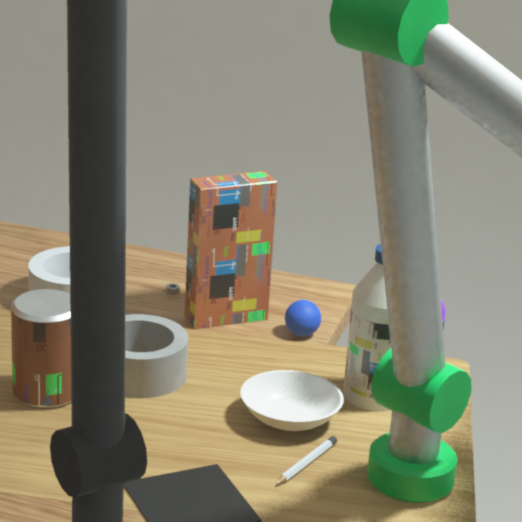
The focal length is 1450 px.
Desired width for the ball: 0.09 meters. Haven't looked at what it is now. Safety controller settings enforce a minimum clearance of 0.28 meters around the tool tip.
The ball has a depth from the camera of 1.68 meters.
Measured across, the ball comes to 0.04 meters.
